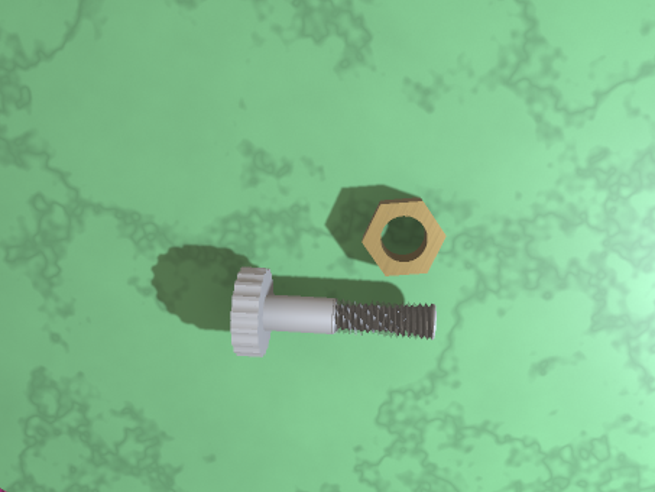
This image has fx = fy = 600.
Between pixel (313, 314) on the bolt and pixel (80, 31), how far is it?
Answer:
19.7 centimeters
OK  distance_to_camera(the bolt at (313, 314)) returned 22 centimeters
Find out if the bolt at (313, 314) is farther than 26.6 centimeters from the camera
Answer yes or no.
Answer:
no
